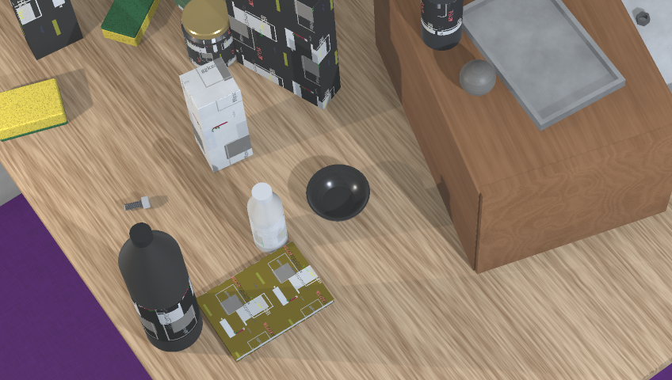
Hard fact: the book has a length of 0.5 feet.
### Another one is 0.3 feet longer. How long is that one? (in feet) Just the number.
0.8

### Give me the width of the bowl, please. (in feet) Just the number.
0.3

